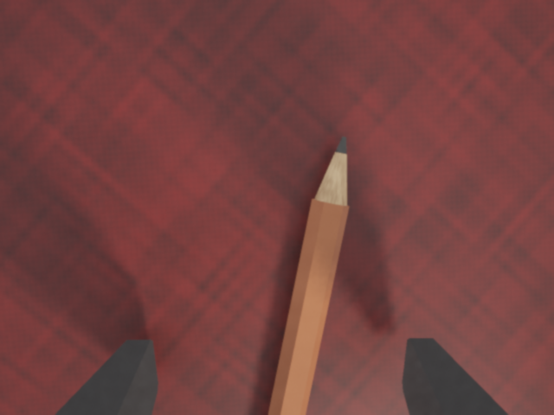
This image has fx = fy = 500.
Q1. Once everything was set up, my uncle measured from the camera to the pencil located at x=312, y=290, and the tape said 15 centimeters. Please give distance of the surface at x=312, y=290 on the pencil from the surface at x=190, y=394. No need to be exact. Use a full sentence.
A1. Going straight from the surface at x=312, y=290 on the pencil to the surface at x=190, y=394 covers 5 centimeters.

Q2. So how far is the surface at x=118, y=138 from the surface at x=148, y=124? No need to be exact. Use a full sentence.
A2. A straight line from the surface at x=118, y=138 to the surface at x=148, y=124 would be 1 centimeter long.

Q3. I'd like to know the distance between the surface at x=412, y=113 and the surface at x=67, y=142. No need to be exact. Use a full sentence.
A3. The direct distance between the surface at x=412, y=113 and the surface at x=67, y=142 works out to 11 centimeters.

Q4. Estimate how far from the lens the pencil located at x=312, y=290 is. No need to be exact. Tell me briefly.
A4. The depth of the pencil located at x=312, y=290 is 15 centimeters.

